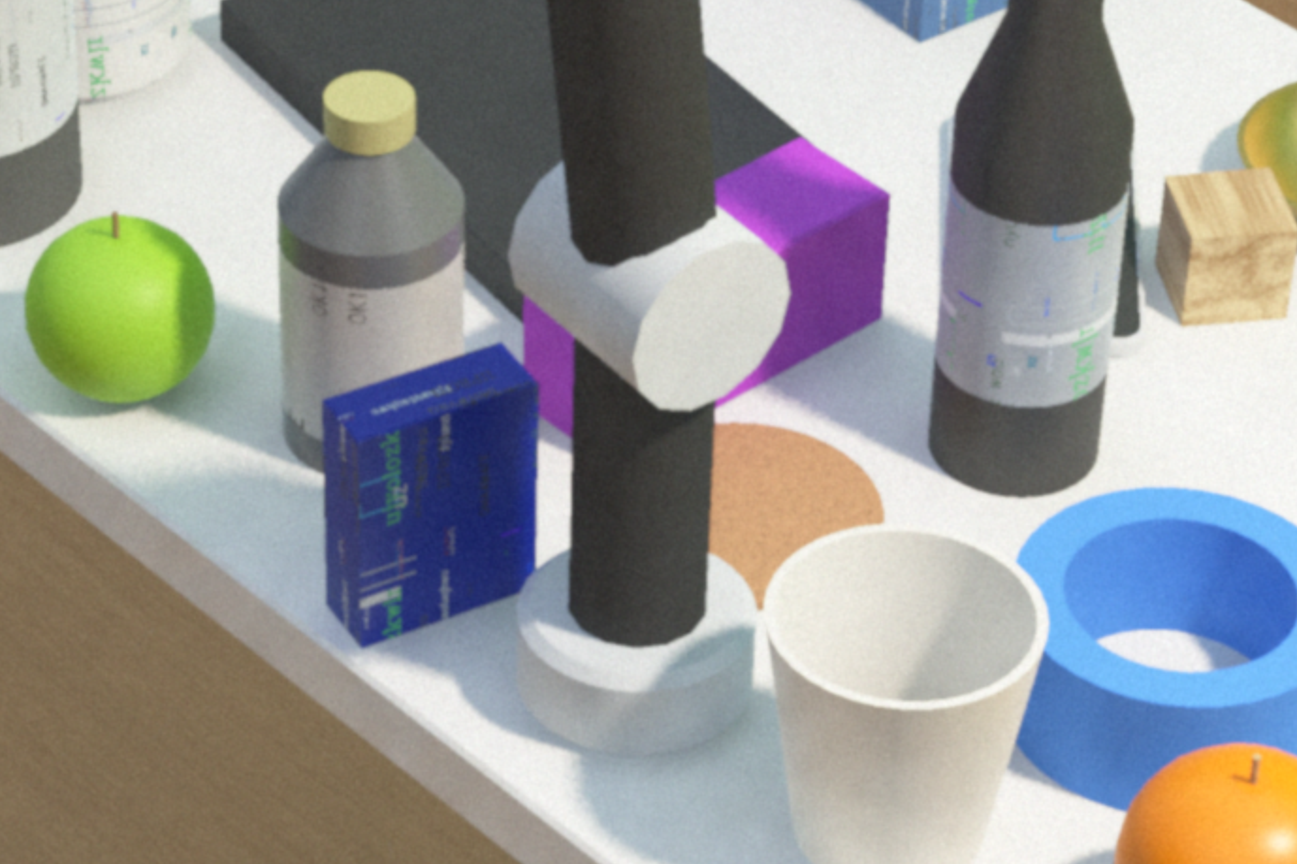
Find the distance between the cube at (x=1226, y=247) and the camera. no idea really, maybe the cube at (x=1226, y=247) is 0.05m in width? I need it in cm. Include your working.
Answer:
True size: about 5.3 cm
Edge pixels: (1155, 252), (1296, 242)
Apparent size = sqrt((1296 - 1155)^2 + (252 - 242)^2) = 141 px
Focal length: about 4650 px
Depth = focal length * true size / apparent size = 4650 * 5.3 / 141 = 174.8 cm
